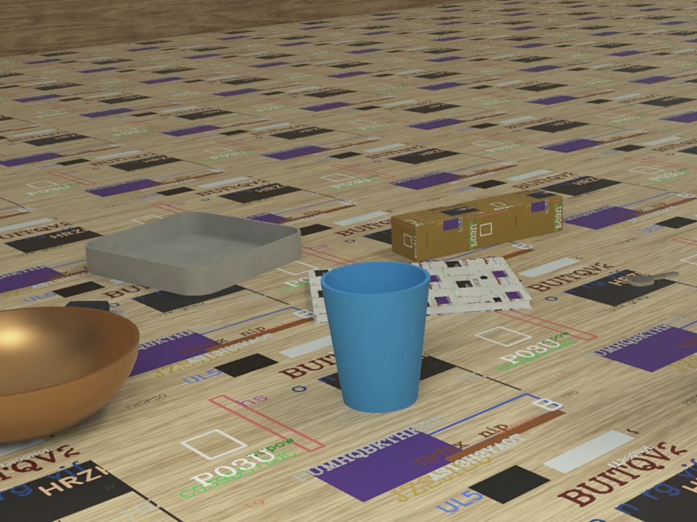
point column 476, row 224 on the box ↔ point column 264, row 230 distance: 22.8 cm.
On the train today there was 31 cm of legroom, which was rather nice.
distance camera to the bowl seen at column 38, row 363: 93.1 cm.
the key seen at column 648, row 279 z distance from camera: 110 cm.
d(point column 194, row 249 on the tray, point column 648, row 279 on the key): 47.8 cm.
